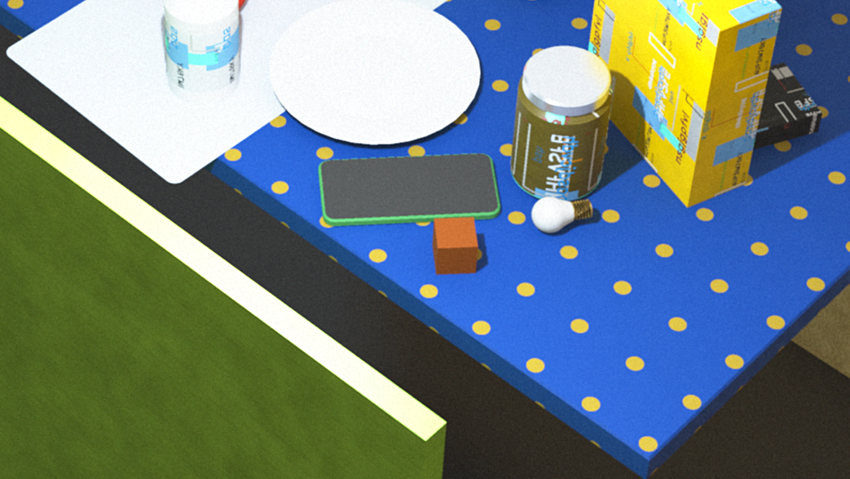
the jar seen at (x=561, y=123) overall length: 0.13 m
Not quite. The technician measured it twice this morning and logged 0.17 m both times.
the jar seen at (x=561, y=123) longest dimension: 0.17 m
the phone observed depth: 2.65 m
